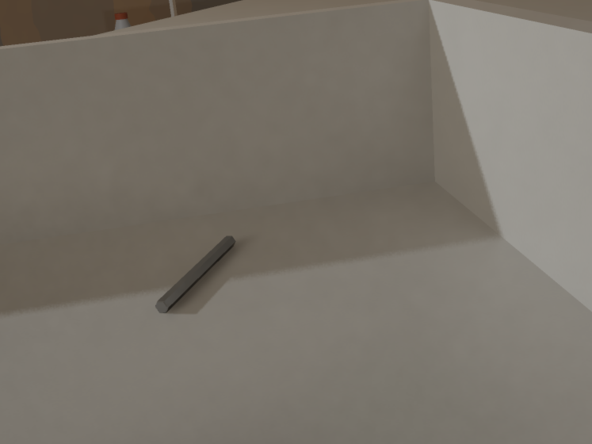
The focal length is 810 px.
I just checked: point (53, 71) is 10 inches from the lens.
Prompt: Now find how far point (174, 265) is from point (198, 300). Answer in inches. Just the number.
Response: 1.1

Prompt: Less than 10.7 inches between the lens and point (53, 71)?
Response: yep

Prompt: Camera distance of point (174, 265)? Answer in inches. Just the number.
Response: 9.4

